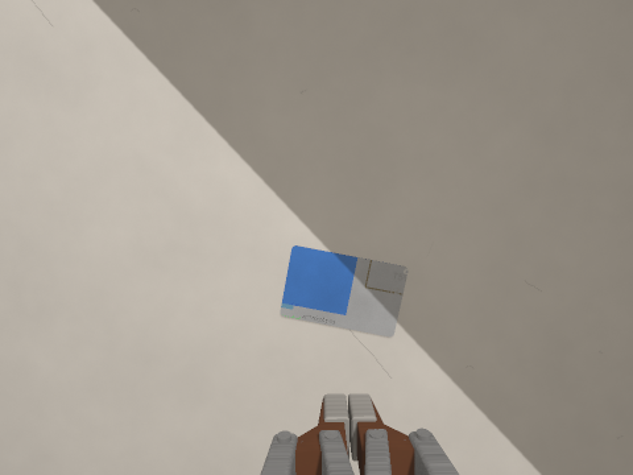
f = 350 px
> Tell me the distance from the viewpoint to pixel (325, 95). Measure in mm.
240 millimetres
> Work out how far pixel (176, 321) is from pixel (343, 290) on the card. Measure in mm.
128 millimetres
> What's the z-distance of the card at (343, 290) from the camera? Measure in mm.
254 millimetres
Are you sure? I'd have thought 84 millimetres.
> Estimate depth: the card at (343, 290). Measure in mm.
254 millimetres
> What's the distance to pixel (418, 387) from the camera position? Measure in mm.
260 millimetres
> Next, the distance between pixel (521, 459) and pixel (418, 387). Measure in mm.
99 millimetres
